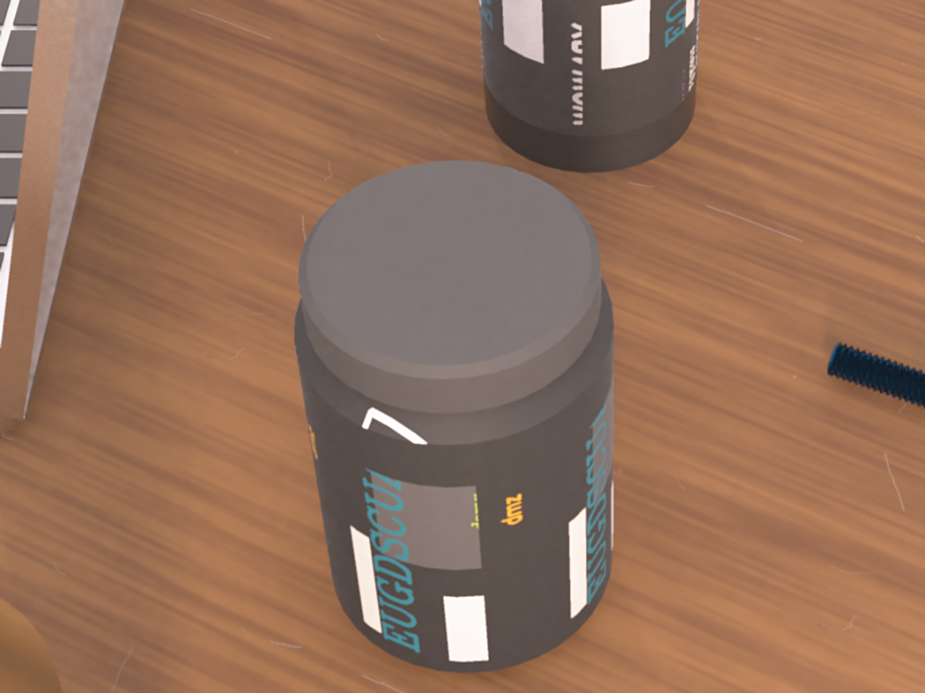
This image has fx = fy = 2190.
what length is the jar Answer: ~4.9 inches
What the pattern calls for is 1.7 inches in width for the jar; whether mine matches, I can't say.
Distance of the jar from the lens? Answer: ~18.1 inches
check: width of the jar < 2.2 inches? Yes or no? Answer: no
